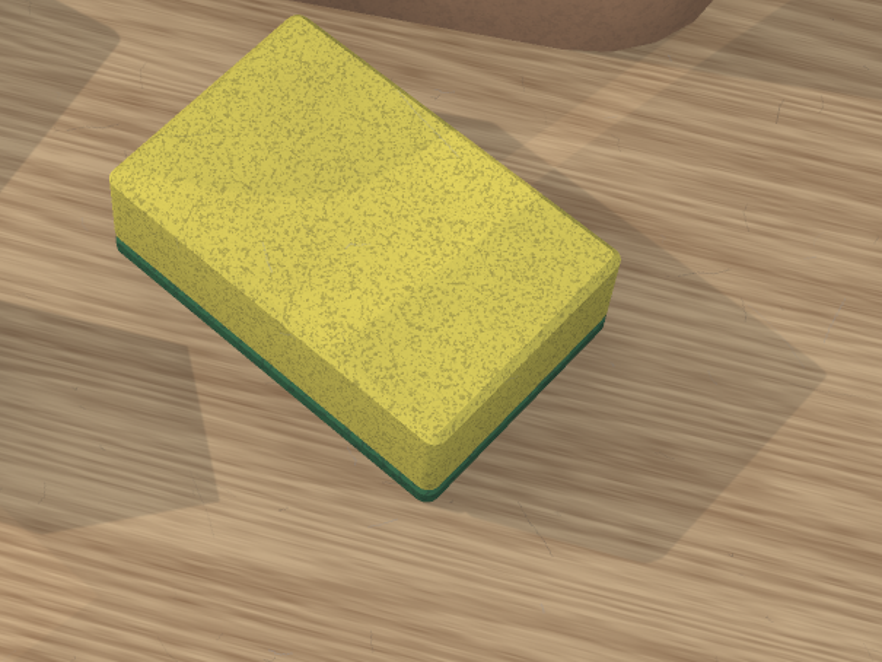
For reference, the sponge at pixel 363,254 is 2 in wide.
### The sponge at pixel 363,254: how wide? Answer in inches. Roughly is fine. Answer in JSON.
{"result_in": 2}

